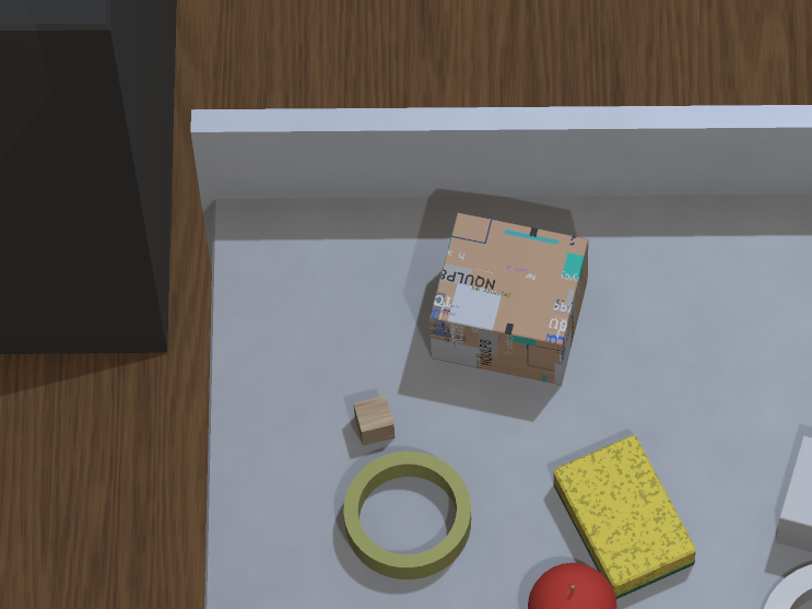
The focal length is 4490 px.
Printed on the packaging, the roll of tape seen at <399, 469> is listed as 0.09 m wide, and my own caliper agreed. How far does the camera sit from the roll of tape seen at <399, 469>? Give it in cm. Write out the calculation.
True span = 9.0 cm (as stated)
Edge pixels: (344, 515), (470, 515)
Apparent span = 470 − 344 = 126 px
Depth = focal length × true span ÷ apparent span = 4490 × 9.0 ÷ 126 = 320.7 cm
